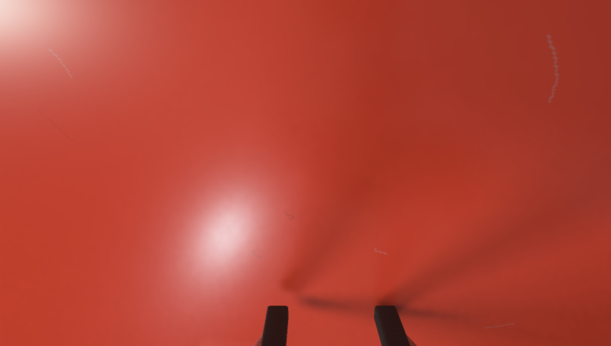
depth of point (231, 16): 3.4 inches.
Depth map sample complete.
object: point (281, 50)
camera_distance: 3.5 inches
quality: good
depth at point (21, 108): 4.4 inches.
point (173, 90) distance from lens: 3.9 inches.
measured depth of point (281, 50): 3.5 inches.
